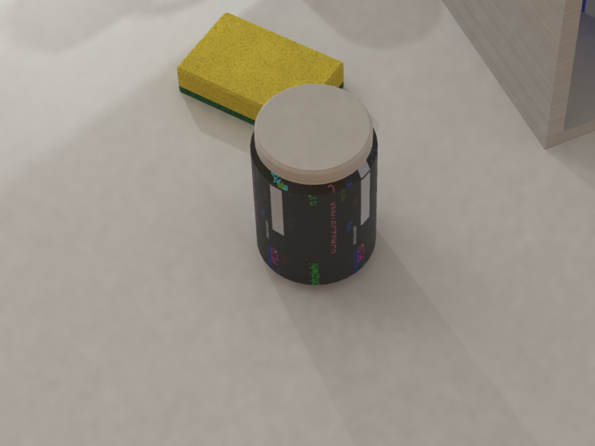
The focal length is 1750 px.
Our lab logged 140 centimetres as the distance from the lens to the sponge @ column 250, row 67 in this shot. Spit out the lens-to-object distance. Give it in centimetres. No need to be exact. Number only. 140
